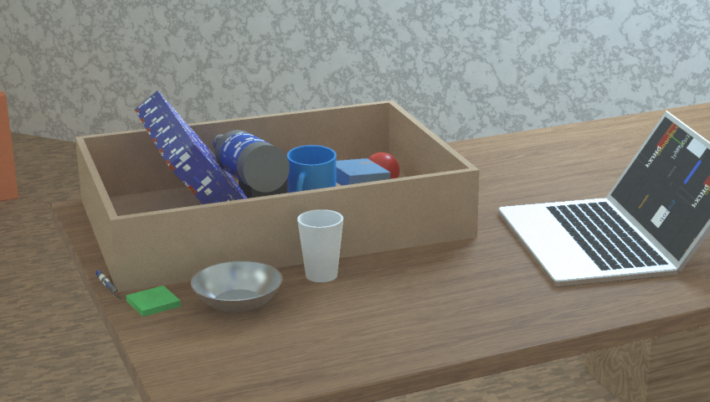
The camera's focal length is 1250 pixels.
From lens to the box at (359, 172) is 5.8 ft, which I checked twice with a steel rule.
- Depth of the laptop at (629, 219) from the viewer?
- About 5.8 ft
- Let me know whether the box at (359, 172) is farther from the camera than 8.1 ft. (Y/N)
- N
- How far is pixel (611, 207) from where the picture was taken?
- About 5.9 ft
